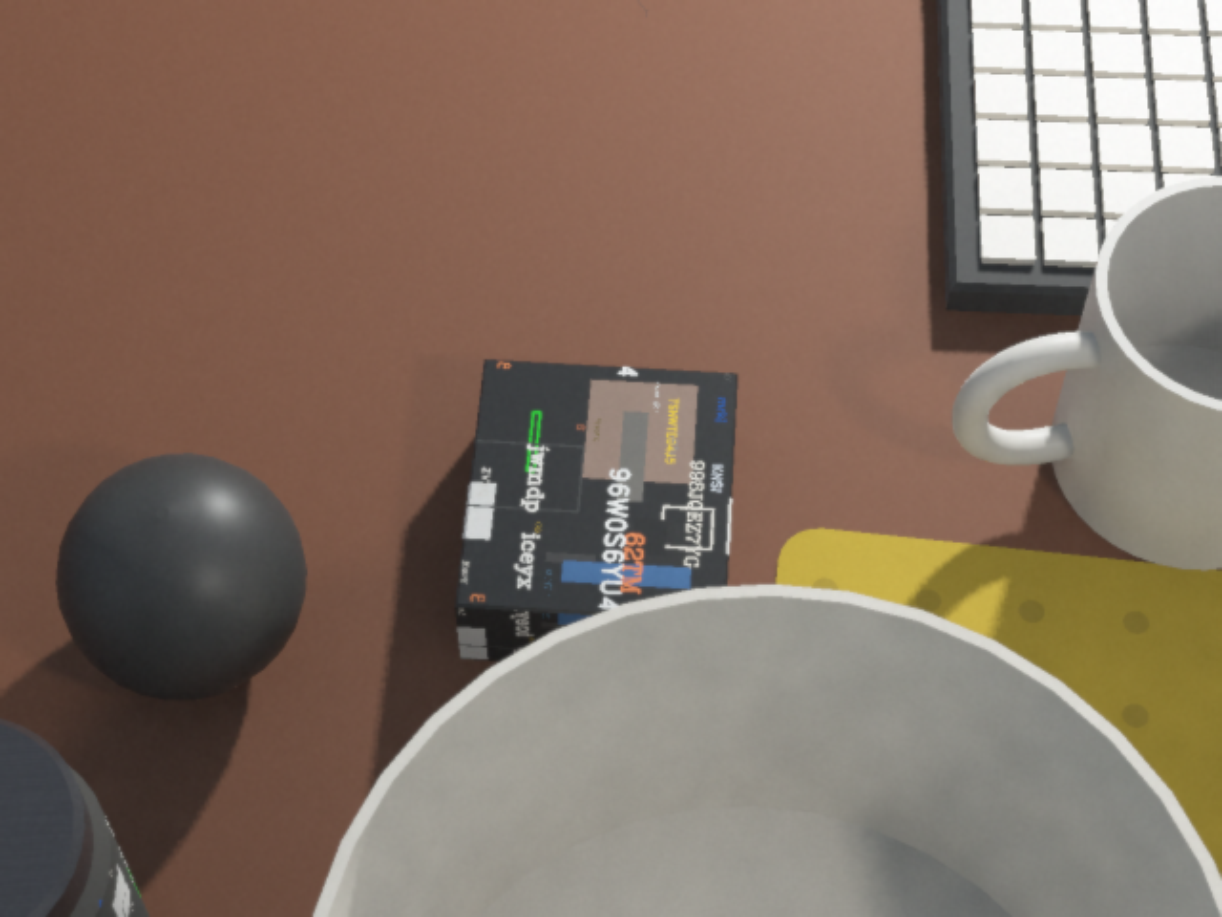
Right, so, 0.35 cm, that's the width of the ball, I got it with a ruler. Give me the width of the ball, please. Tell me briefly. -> I think there's been a mix-up: it looks like 6.4 cm, not 0.35 cm.
